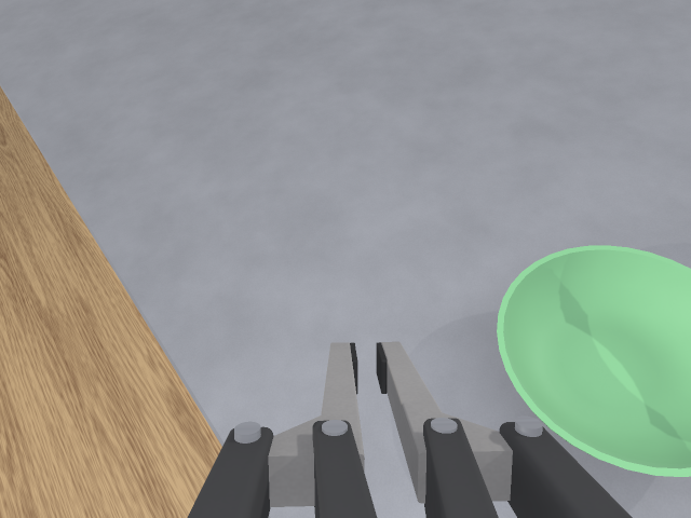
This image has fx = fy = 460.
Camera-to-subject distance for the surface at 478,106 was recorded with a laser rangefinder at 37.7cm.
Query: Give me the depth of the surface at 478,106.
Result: 37.7cm
